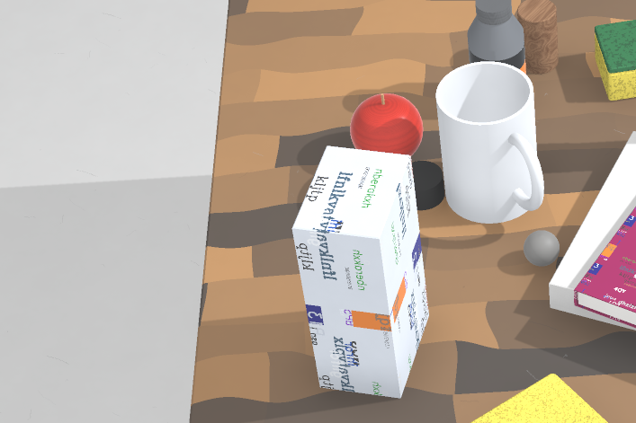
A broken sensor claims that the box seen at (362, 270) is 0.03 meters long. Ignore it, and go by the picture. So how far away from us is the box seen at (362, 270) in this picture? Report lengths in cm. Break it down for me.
Actual span ≈ 19.1 cm
Edges: (346, 148), (374, 394)
Span in pixels = √((374 − 346)² + (394 − 148)²) = 248 px
Focal length ≈ 2050 px
Distance = focal length × actual span ÷ span in pixels = 2050 × 19.1 ÷ 248 = 157.9 cm
